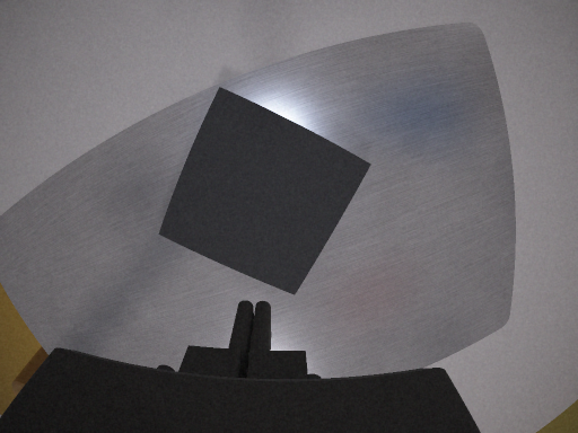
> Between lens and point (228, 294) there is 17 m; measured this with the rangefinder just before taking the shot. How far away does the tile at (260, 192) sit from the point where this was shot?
14.3 cm
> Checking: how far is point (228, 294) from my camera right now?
I think there's been a mix-up: it looks like 16.9 cm, not 17 m.
